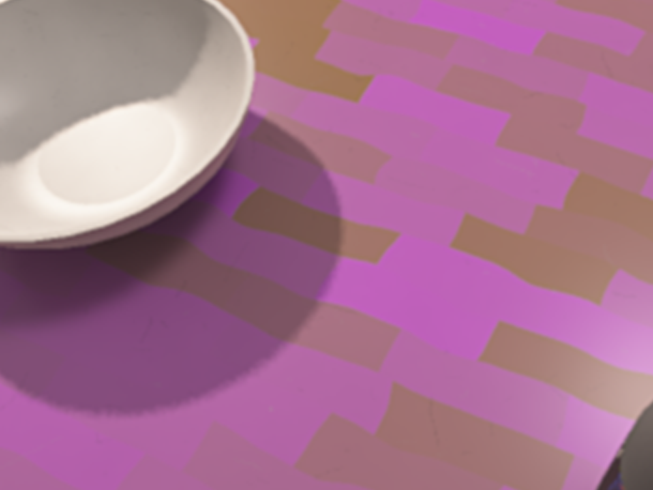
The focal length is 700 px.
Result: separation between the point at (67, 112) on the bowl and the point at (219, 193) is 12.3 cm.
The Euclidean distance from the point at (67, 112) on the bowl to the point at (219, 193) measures 12.3 cm.
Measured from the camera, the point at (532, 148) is 42.3 cm away.
